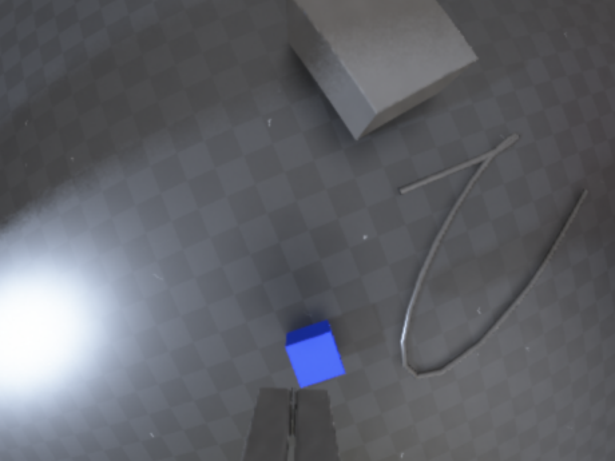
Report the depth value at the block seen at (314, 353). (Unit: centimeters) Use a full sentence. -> The distance from the camera to the block seen at (314, 353) is 20.6 centimeters.
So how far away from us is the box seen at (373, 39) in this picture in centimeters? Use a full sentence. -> The depth of the box seen at (373, 39) is 16.5 centimeters.
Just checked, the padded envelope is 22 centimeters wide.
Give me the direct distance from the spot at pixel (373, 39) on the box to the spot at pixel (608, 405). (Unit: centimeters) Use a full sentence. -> The vector from the spot at pixel (373, 39) on the box to the spot at pixel (608, 405) has a length of 34.7 centimeters.
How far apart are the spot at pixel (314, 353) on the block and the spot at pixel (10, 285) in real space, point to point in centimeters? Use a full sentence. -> As the crow flies, the spot at pixel (314, 353) on the block to the spot at pixel (10, 285) is 22.8 centimeters.
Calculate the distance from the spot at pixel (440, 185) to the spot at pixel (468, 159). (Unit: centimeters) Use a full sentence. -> A string stretched from the spot at pixel (440, 185) to the spot at pixel (468, 159) would measure 2.6 centimeters.
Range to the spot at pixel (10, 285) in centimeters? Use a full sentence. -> The spot at pixel (10, 285) is at a depth of 22.5 centimeters.
